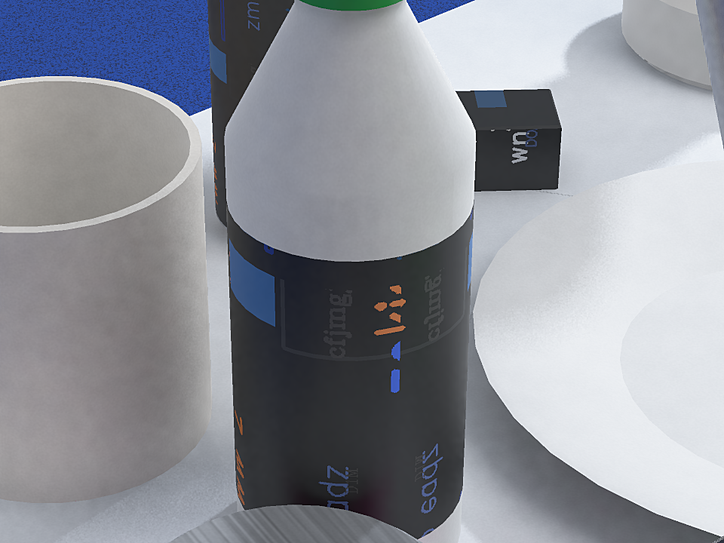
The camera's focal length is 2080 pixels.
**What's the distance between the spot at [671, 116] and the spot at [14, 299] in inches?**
Approximately 12.3 inches

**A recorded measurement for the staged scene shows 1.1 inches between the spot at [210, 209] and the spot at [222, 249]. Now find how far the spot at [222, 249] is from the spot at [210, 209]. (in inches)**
1.1 inches

